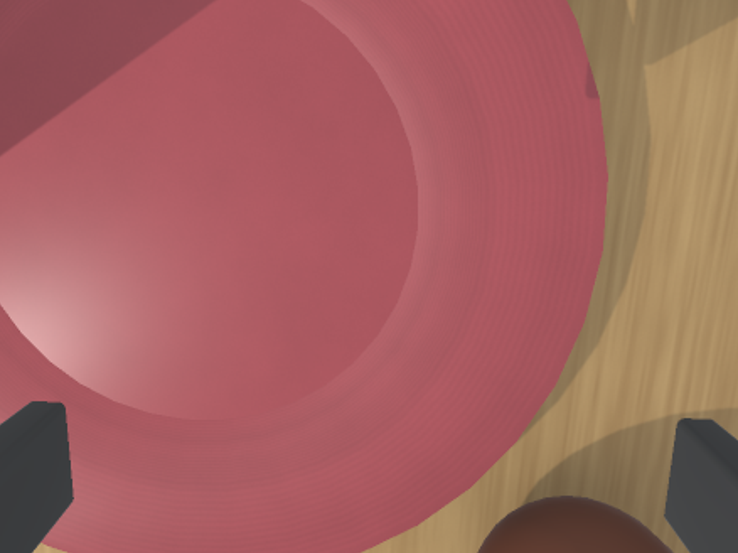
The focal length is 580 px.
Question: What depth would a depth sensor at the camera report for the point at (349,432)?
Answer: Around 19.7 cm.

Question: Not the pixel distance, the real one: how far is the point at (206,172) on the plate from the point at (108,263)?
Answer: Around 4.5 cm.

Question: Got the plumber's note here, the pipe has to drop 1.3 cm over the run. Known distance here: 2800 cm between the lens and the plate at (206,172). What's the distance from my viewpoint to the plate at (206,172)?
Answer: 2800 cm can't be right. It looks like about 17.9 cm.

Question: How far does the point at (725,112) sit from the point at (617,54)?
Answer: Around 3.7 cm.

